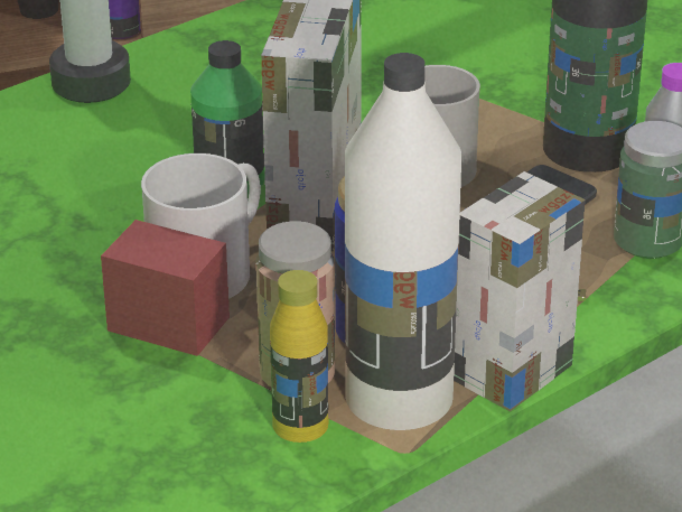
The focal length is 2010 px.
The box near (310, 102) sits 5.7 ft from the camera.
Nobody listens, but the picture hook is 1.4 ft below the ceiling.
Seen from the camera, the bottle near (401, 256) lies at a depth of 5 ft.
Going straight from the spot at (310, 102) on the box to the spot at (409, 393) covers 0.9 ft.
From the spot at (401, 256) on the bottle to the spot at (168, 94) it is 2 ft.
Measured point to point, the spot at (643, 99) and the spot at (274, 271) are 2 ft apart.
